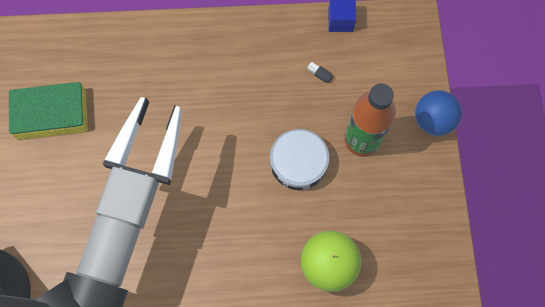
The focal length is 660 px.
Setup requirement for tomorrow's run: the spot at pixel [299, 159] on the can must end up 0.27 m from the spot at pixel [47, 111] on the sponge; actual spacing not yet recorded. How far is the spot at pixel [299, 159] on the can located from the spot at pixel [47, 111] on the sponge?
~0.375 m
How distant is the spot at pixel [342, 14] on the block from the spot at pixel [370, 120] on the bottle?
~0.23 m
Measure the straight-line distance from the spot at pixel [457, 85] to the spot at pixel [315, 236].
~1.013 m
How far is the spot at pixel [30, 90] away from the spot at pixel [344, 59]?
~0.477 m
